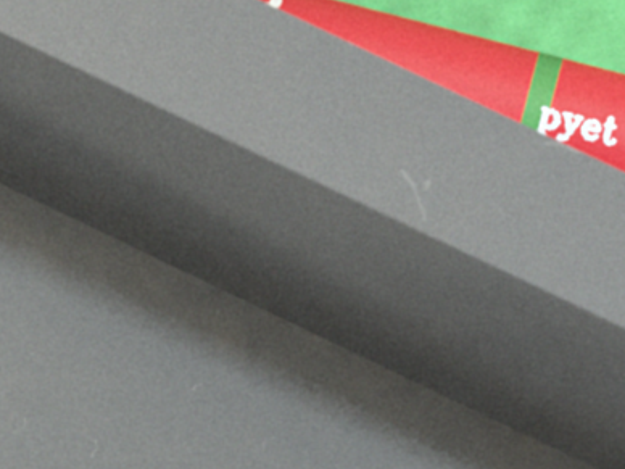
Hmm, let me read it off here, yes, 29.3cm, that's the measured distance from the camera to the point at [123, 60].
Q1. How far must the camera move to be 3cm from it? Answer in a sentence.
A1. That comes to 26.3cm.

